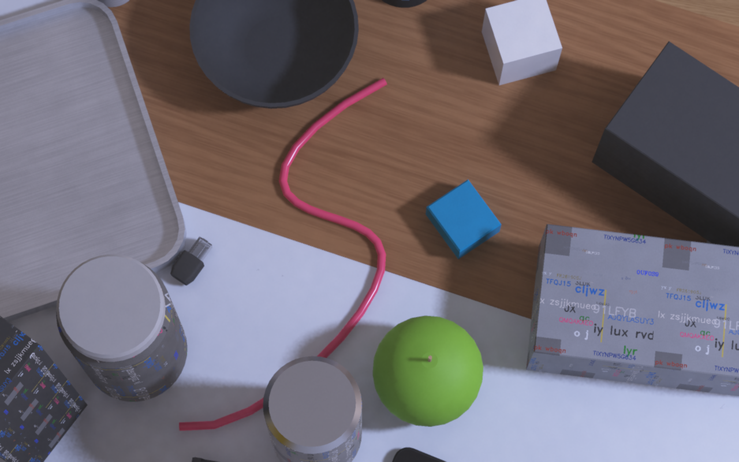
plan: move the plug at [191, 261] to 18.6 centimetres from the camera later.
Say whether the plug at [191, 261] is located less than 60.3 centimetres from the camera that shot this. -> no
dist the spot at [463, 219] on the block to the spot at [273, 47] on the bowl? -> ~20.3 centimetres
